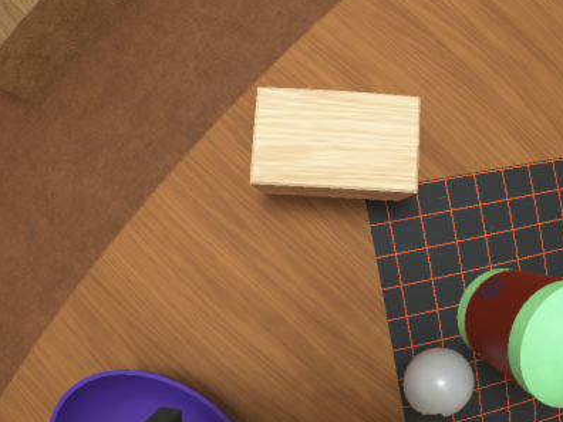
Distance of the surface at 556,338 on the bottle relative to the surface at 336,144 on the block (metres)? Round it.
Approx. 0.14 m.
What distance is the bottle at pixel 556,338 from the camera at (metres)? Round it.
Approx. 0.16 m.
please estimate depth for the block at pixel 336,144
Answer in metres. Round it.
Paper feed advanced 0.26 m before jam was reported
Approx. 0.22 m.
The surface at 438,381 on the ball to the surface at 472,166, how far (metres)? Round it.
Approx. 0.14 m.
